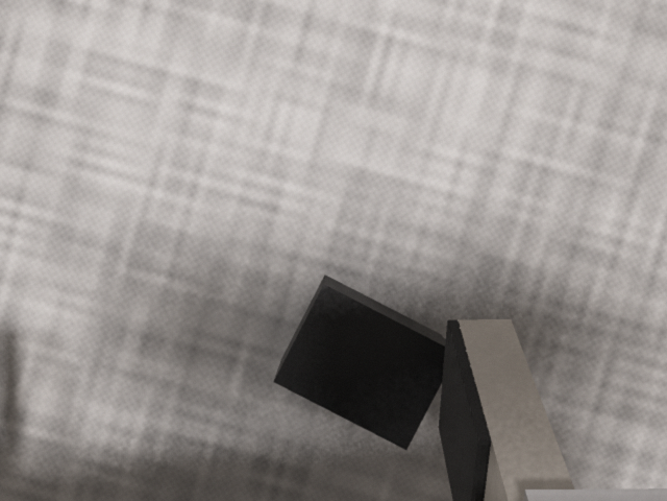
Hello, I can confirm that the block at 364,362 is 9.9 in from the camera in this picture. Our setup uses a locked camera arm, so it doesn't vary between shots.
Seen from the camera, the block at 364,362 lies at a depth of 9.9 in.
